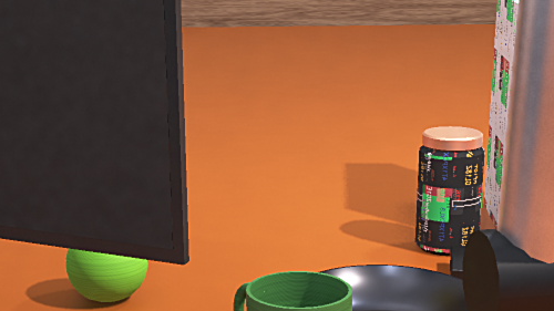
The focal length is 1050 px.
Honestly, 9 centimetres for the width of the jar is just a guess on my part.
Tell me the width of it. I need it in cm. ~6.9 centimeters
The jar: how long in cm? ~14.5 centimeters
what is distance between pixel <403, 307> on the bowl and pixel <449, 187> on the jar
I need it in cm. ~19.3 centimeters
